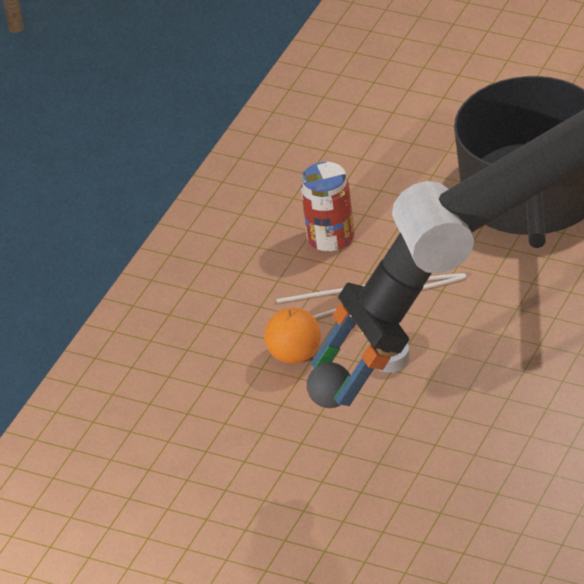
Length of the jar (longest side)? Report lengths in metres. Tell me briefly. Around 0.12 m long.
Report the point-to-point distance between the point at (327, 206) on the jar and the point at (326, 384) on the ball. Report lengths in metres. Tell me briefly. It's about 0.41 m.
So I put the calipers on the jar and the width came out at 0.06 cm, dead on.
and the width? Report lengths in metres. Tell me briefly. 0.06 cm can't be right. It looks like about 0.06 m.
